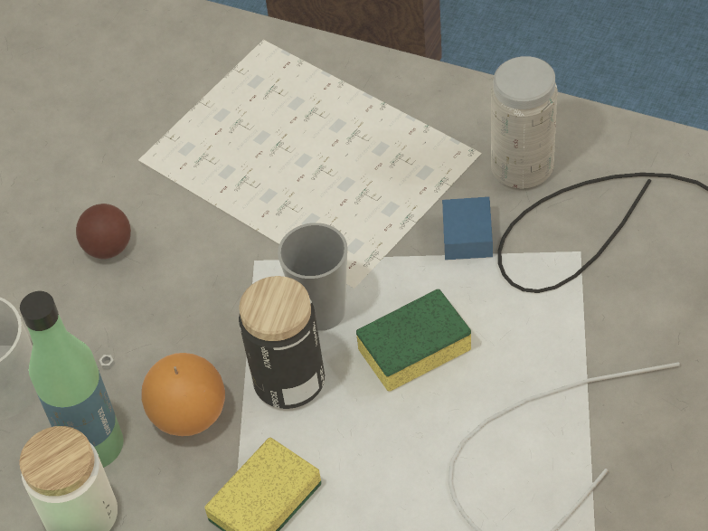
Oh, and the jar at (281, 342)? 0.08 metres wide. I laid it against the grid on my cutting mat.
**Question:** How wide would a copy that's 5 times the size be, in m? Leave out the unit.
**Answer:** 0.4

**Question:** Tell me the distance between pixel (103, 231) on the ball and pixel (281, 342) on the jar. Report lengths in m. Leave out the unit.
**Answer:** 0.33

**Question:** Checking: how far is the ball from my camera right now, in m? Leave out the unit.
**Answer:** 1.95

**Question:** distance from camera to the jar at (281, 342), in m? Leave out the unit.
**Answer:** 1.73

